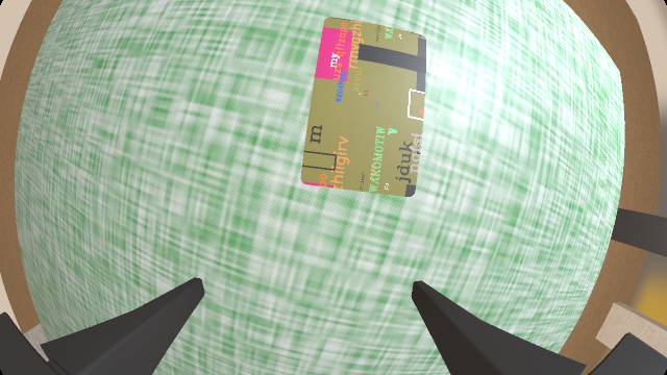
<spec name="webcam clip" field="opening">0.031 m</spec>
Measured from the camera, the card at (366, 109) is 0.104 m away.
